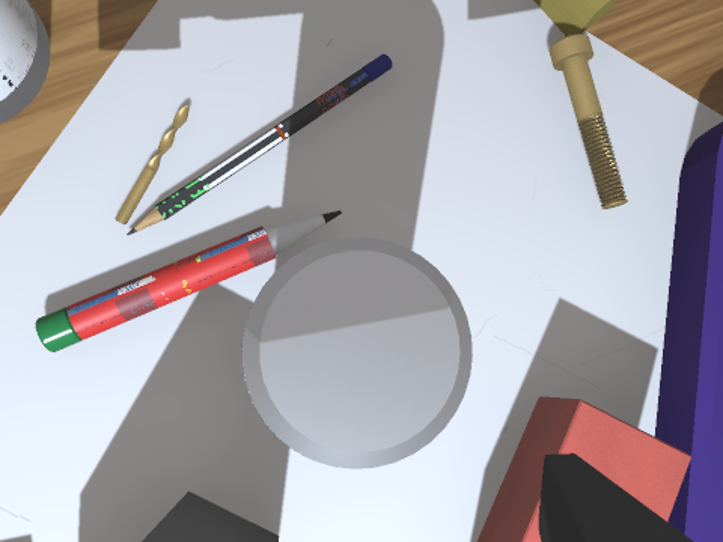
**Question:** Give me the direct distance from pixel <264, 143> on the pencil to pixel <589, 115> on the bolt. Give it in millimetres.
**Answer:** 143 mm or so.

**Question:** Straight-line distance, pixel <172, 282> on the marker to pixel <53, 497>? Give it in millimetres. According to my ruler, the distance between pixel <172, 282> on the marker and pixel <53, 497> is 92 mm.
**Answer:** 92 mm

